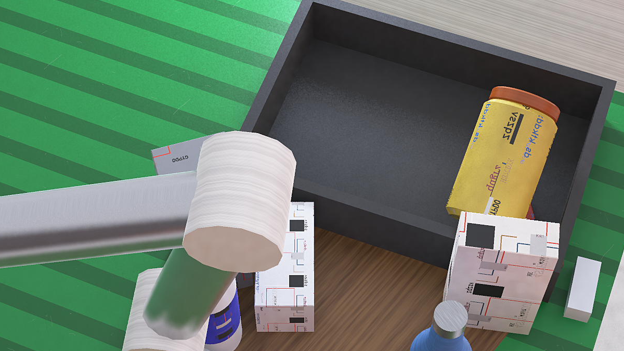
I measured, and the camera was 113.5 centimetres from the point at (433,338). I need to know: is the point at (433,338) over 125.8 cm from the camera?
No
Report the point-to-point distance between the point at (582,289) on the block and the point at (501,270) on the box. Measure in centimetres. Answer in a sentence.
The Euclidean distance from the point at (582,289) on the block to the point at (501,270) on the box measures 17.3 cm.
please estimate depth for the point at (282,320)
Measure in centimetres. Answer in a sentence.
The z-distance from the camera to the point at (282,320) is 133.4 cm.
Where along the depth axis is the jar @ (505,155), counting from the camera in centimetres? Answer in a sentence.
Seen from the camera, the jar @ (505,155) lies at a depth of 132 cm.
